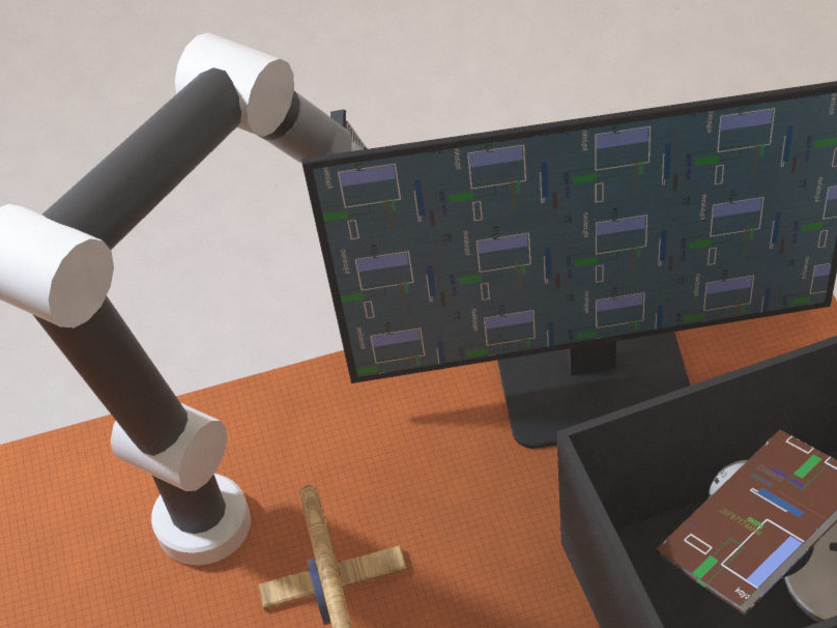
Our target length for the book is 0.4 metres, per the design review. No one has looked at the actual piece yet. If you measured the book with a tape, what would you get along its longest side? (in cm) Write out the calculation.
Distance ≈ 147.8 cm
Opposite edges: (699, 582), (825, 455)
Span in the image = √((825 − 699)² + (582 − 455)²) = 179 px
Focal length ≈ 1520 px
Actual span = distance × span in the image / focal length = 147.8 × 179 / 1520 = 17.4 cm
